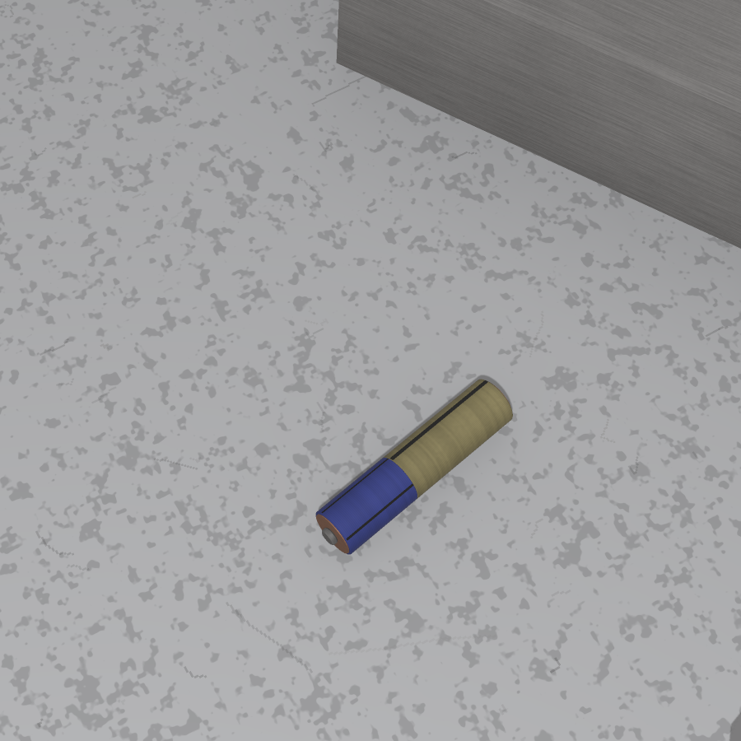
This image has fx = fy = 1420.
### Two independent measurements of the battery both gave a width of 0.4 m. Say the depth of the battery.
10.8 inches

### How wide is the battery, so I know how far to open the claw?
It looks closer to 0.4 inches, so I'd double-check that 0.4 m.

